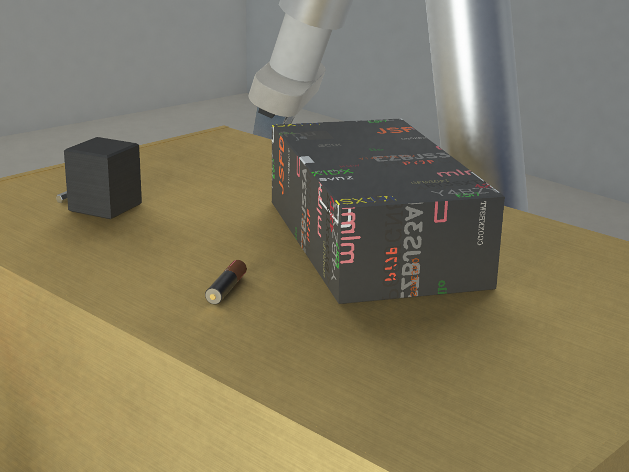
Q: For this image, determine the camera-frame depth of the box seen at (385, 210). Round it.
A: 0.56 metres
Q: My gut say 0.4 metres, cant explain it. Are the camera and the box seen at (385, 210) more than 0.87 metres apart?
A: no
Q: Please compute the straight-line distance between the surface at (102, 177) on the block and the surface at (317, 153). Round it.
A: 0.15 metres
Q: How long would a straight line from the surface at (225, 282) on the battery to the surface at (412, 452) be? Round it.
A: 0.18 metres
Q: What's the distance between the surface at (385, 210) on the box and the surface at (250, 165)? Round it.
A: 0.28 metres
